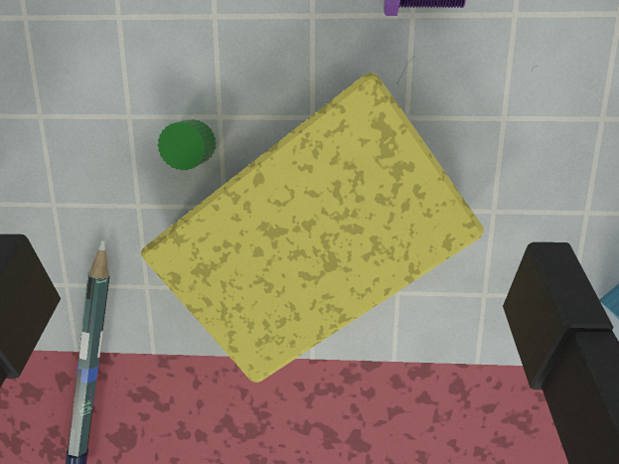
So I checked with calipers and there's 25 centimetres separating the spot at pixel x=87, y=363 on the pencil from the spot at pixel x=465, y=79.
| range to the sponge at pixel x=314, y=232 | 21.2 centimetres |
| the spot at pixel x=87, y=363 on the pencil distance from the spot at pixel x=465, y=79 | 25 centimetres |
